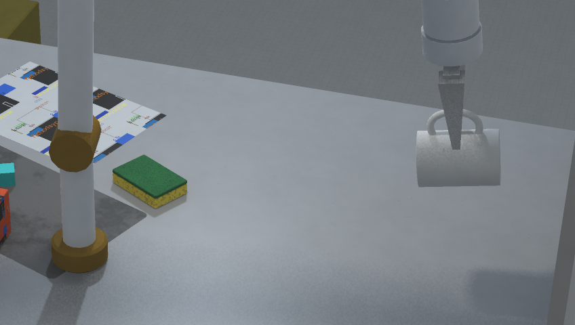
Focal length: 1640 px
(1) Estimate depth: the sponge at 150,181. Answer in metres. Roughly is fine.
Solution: The camera is 2.5 m from the sponge at 150,181.
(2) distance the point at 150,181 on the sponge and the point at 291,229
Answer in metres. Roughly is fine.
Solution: 0.2 m
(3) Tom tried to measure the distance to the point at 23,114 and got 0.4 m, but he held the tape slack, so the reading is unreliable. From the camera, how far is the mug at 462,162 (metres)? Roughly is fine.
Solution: Roughly 2.2 m.
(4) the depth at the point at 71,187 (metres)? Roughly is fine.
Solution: 2.3 m from the camera.
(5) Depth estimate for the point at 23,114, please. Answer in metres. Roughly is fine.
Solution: It's about 2.7 m away.
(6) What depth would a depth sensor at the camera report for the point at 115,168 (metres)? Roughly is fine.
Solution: 2.5 m, roughly.
